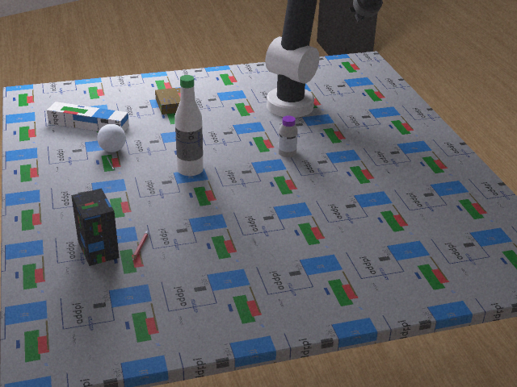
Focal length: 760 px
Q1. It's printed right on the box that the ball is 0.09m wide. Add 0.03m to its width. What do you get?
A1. Going by the figure you gave, it's 0.12m.

